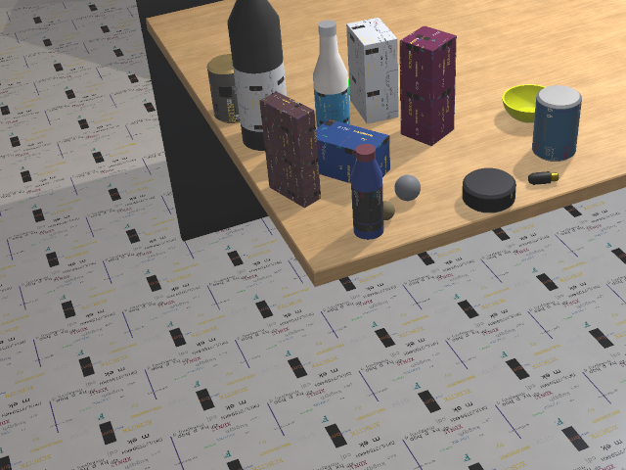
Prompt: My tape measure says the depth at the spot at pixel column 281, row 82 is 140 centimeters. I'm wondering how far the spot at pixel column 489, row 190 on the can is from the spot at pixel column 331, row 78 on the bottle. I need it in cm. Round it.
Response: It comes to 27 centimeters.

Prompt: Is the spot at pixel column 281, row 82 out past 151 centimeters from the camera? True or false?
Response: false

